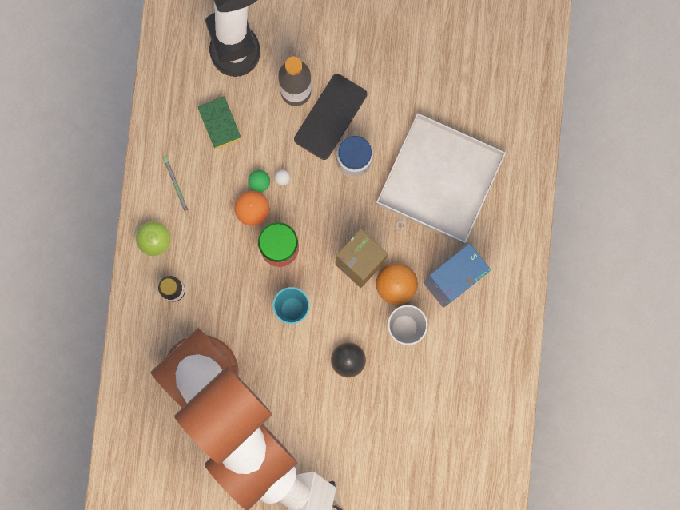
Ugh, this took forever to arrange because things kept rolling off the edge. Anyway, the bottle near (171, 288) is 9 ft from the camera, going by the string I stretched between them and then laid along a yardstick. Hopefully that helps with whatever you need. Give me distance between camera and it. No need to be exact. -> The camera is 9 ft from the bottle near (171, 288).
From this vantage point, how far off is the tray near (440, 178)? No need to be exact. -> Depth: 9 ft.
